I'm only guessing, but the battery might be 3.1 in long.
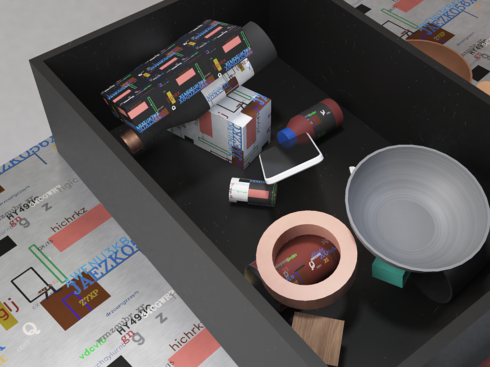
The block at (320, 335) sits 29.5 in from the camera.
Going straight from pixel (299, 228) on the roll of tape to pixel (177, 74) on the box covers 9.1 in.
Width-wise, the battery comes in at 1.3 in.
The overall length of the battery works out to 2.4 in.
